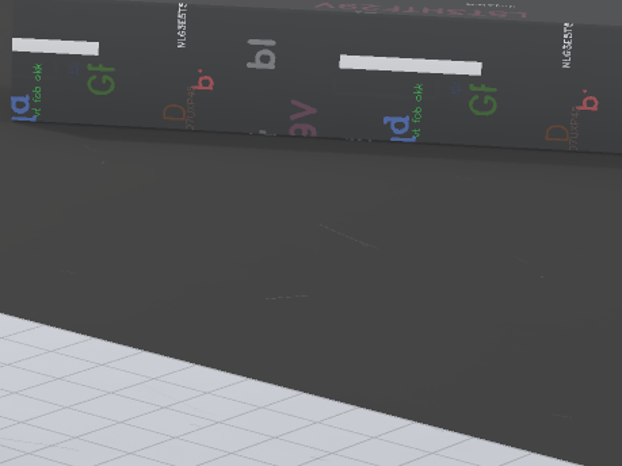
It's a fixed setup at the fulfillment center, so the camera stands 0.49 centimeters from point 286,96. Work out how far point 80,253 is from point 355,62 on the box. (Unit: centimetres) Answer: Roughly 15.8 centimeters.
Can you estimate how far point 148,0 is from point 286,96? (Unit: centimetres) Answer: About 4.9 centimeters apart.
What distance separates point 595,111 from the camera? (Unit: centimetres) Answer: Looks like 109.5 centimeters.
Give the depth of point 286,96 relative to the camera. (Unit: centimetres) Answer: About 110 centimeters, going by the photo. Is 0.49 centimeters a typo?
